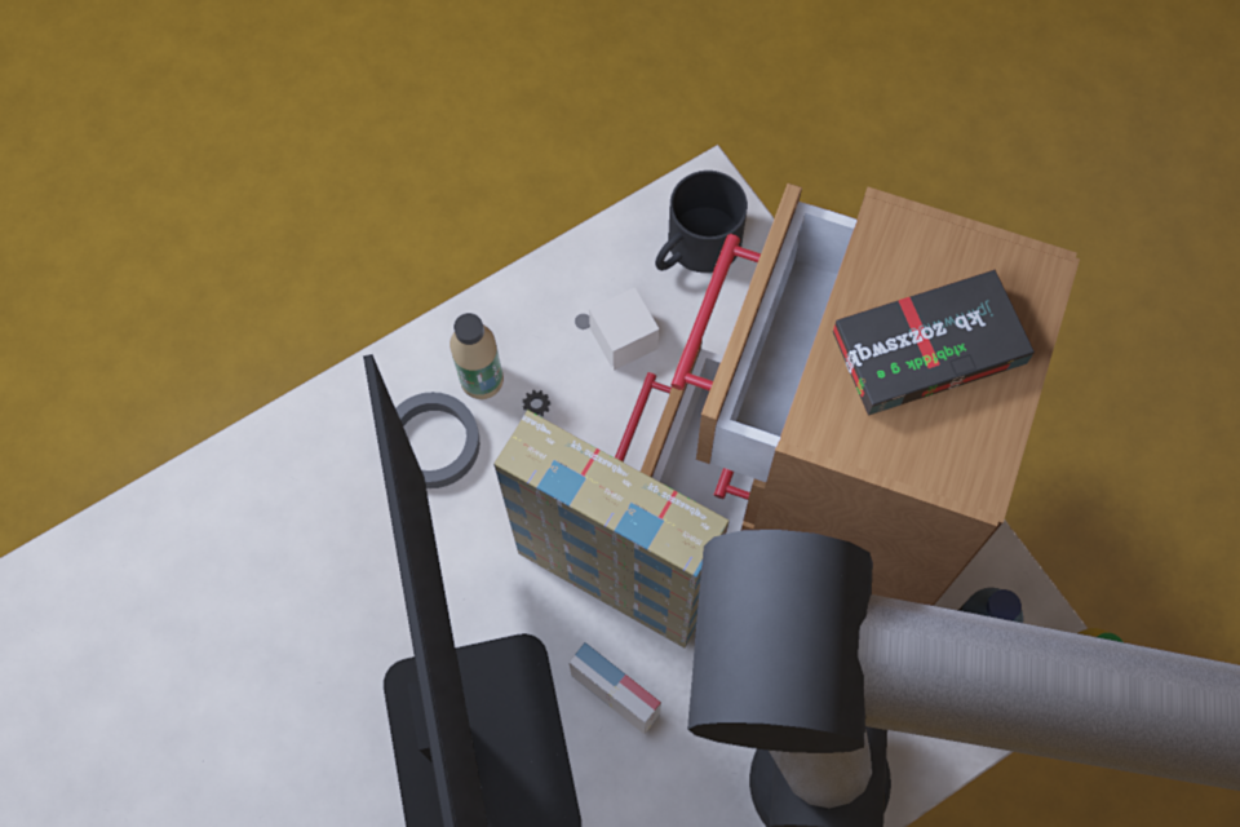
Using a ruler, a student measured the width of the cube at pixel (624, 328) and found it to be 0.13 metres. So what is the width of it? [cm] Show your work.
Real span ≈ 13.0 cm (from the question)
There's nothing to calculate: the width is 13.0 cm.
